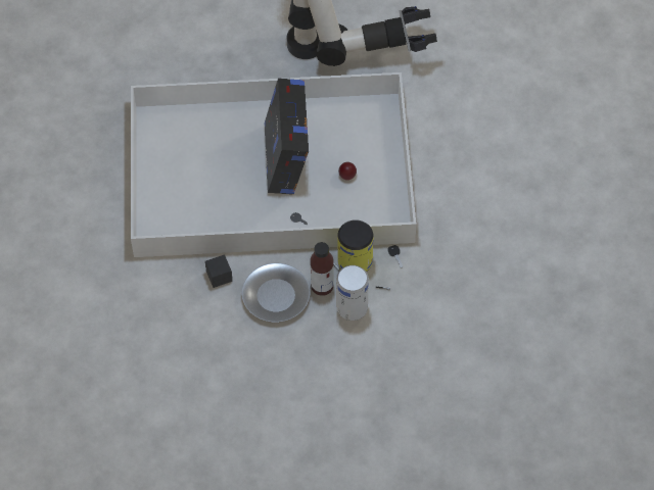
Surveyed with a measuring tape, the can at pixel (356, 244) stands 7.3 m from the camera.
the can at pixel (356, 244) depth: 7.3 m
